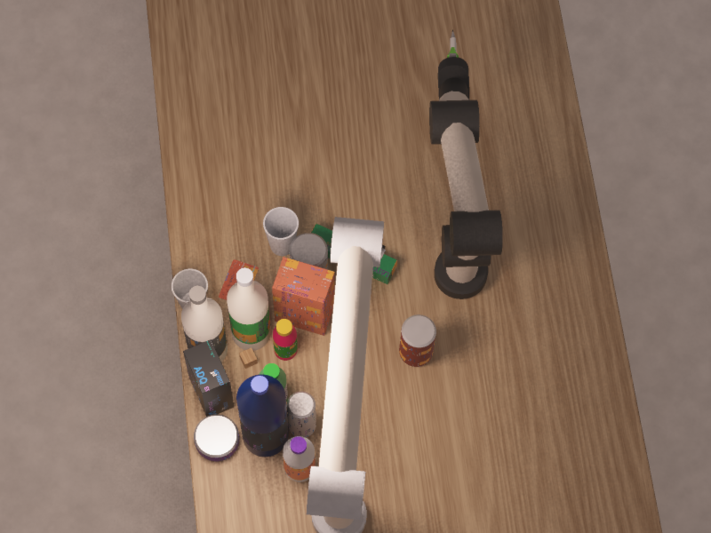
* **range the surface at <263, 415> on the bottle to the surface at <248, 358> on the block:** 0.29 meters.
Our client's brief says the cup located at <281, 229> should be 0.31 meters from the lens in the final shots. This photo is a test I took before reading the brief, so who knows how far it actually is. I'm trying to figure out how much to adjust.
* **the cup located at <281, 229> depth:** 3.52 meters.
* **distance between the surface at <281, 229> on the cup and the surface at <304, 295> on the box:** 0.26 meters.
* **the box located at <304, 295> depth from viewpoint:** 3.3 meters.
